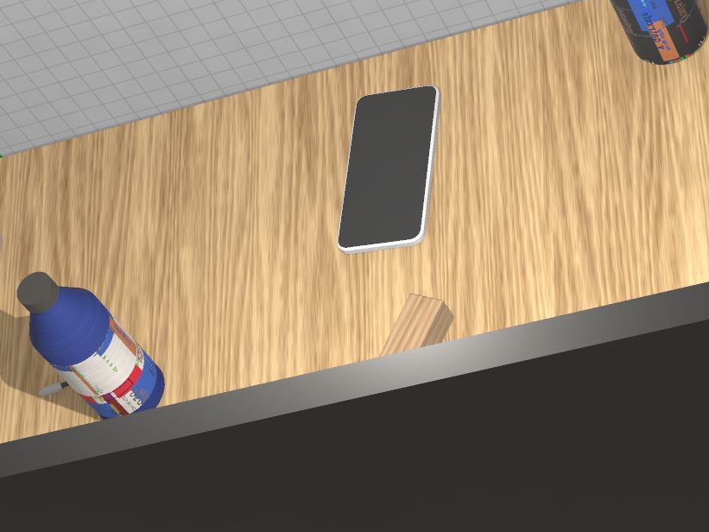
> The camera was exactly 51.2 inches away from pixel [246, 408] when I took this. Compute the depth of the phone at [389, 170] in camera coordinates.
Along the camera's viewing axis, the phone at [389, 170] is 88.3 inches out.
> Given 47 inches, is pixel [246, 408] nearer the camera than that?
no
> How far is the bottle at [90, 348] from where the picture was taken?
Along the camera's viewing axis, the bottle at [90, 348] is 83.3 inches out.
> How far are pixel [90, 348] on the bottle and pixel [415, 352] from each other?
As the crow flies, pixel [90, 348] on the bottle to pixel [415, 352] is 34.7 inches.
